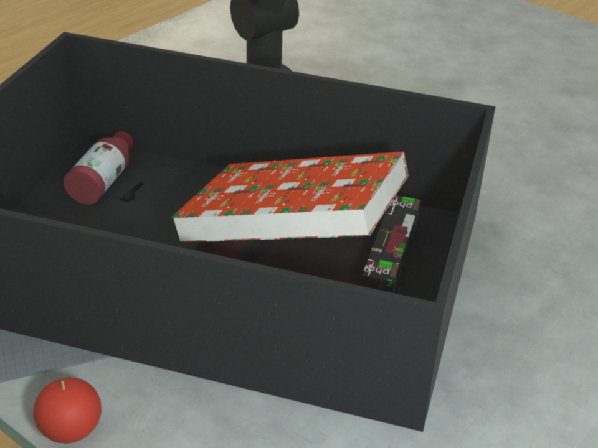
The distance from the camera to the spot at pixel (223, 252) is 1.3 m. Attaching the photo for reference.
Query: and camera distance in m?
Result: According to the information above, 1.3 m.
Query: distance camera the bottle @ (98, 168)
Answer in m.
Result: It's 1.511 m away.
